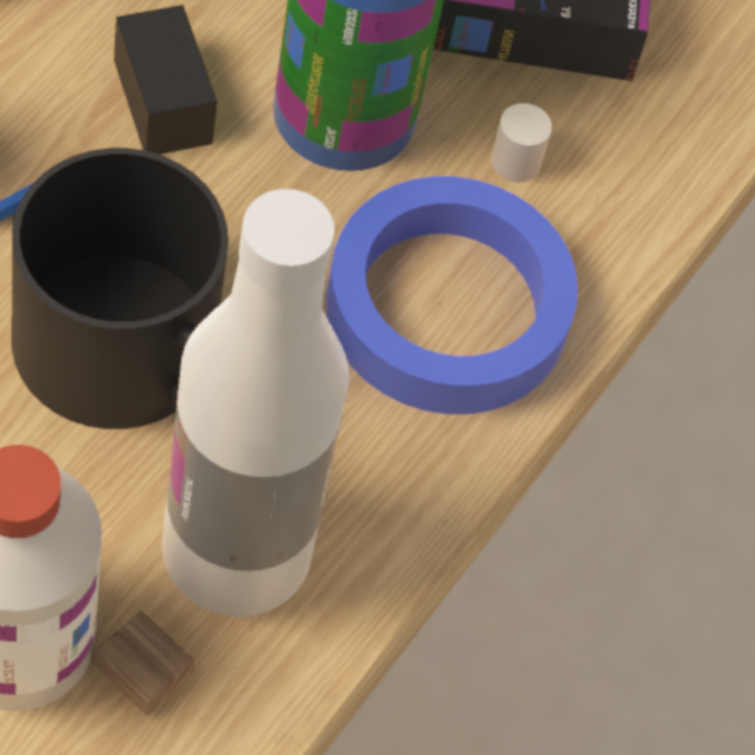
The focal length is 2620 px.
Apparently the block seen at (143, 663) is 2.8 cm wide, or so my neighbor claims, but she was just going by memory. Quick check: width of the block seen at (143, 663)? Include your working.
Distance ≈ 99.7 cm
Opposite edges: (115, 633), (173, 691)
Size in pixels = √((173 − 115)² + (691 − 633)²) = 82 px
Actual size = distance × size in pixels / focal length = 99.7 × 82 / 2620 = 3.1 cm
